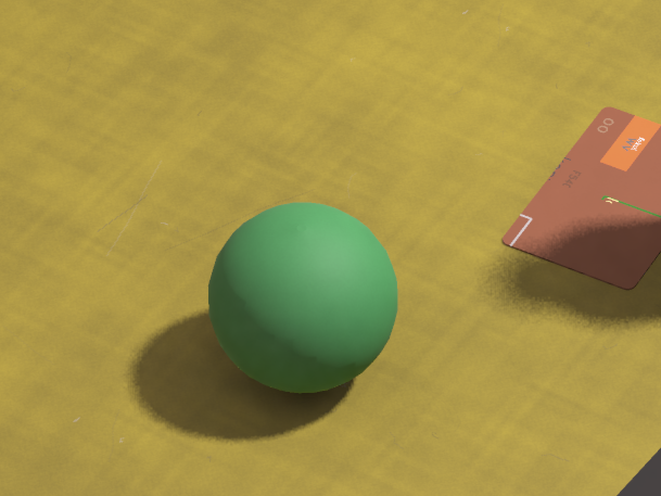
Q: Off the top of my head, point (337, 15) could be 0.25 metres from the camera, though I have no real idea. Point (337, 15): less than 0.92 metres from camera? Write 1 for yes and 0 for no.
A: 0
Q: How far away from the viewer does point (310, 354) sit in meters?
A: About 1.5 metres
